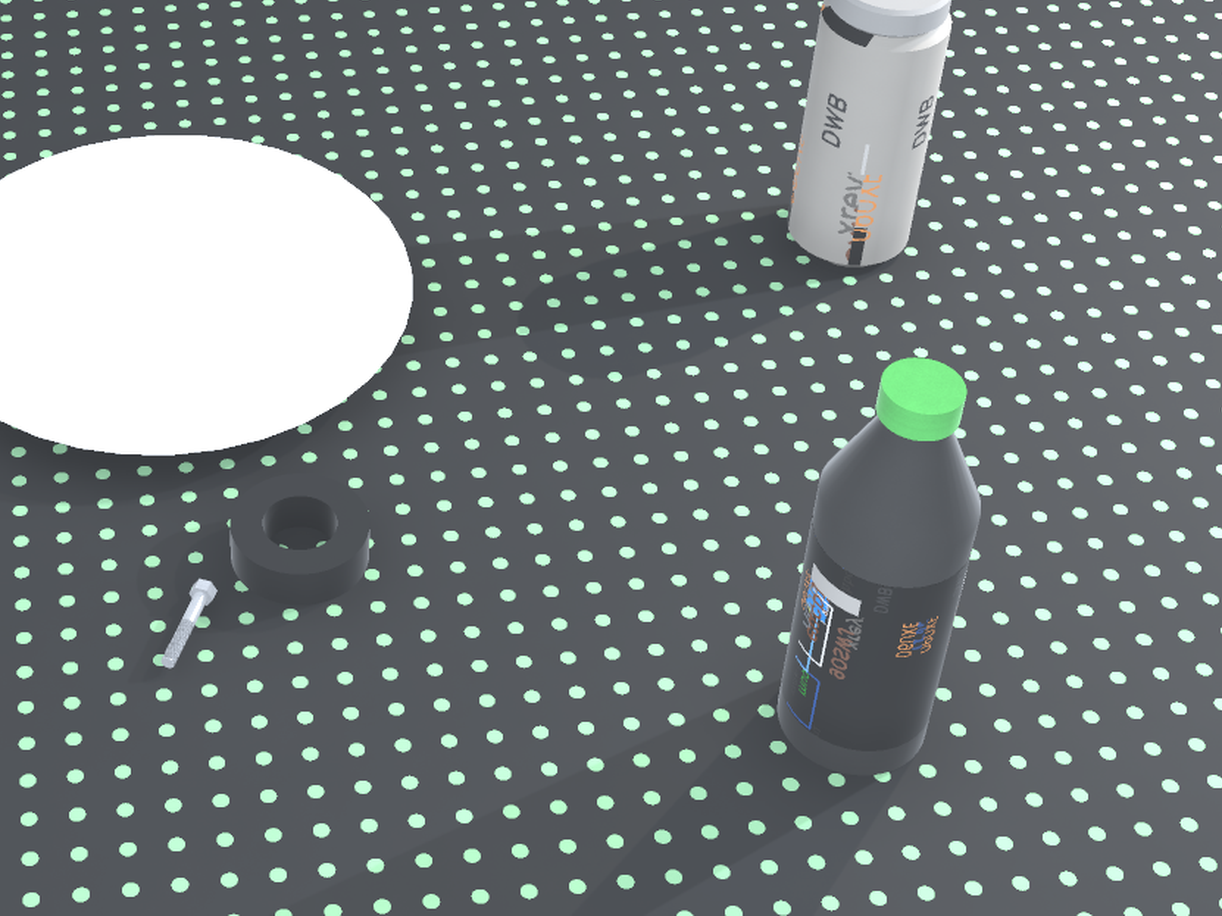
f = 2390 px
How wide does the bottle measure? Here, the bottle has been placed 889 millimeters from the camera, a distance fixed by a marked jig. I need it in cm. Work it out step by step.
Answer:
Depth ≈ 88.9 cm (from the question)
Edge pixels: (807, 550), (964, 581)
Apparent size = √((964 − 807)² + (581 − 550)²) = 160 px
Actual size = depth × apparent size / focal length = 88.9 × 160 / 2390 = 6.0 cm
